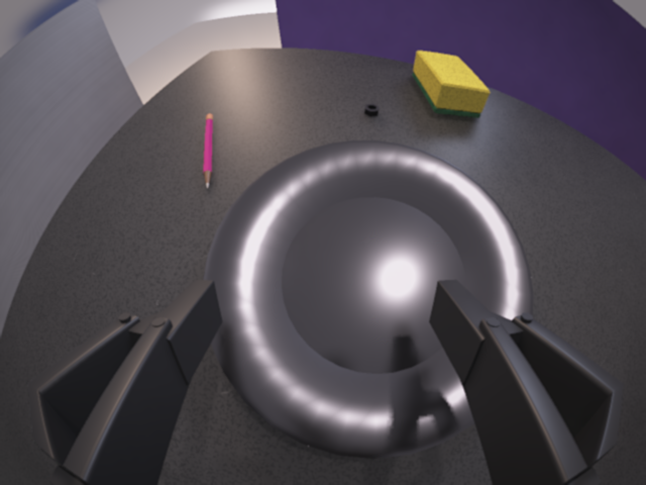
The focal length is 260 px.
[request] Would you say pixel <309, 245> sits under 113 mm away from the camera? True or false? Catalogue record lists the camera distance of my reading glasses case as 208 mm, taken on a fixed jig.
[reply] False
